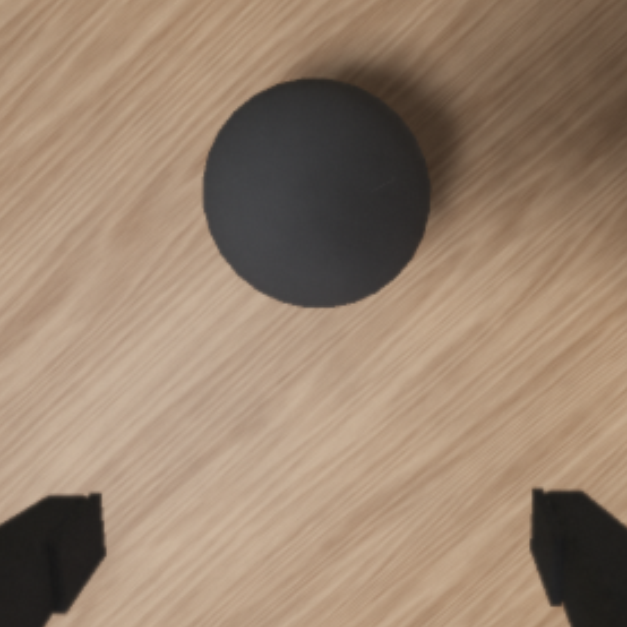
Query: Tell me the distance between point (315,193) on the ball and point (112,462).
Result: roughly 141 mm
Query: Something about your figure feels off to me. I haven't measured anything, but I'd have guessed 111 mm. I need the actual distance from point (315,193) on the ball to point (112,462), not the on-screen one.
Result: roughly 141 mm
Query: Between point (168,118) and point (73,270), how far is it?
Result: roughly 61 mm
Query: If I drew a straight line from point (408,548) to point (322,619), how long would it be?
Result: roughly 42 mm
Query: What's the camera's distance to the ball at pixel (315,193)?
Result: roughly 203 mm
